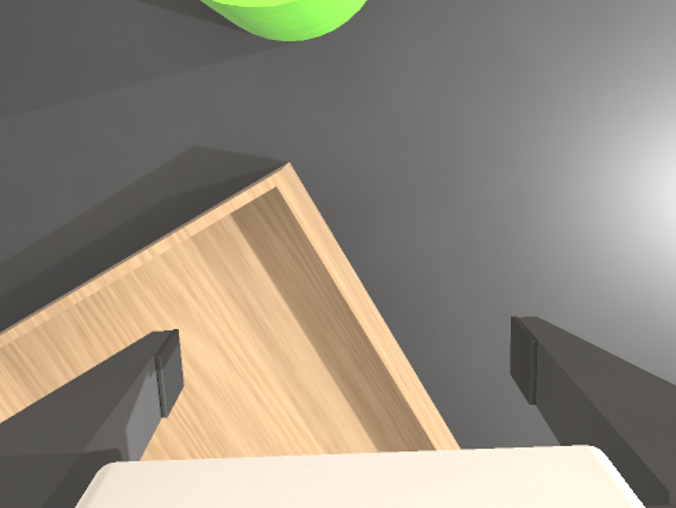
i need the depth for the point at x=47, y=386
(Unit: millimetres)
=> Roughly 326 millimetres.
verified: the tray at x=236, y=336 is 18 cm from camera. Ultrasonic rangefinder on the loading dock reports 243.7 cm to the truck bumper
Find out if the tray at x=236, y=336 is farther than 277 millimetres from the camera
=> No.
